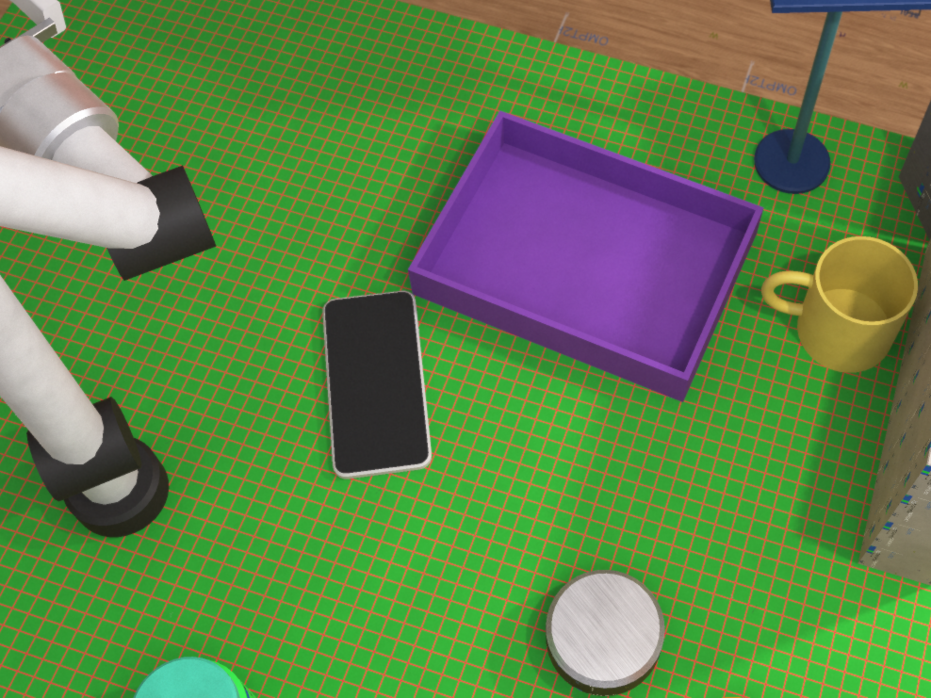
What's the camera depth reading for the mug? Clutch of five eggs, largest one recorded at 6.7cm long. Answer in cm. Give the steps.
Real span: about 10.6 cm
Edges: (800, 339), (903, 254)
Span in the image = sqrt((903 - 800)^2 + (339 - 254)^2) = 134 px
Focal length: about 1300 px
Distance from the camera = focal length * real span / span in the image = 1300 * 10.6 / 134 = 102.8 cm
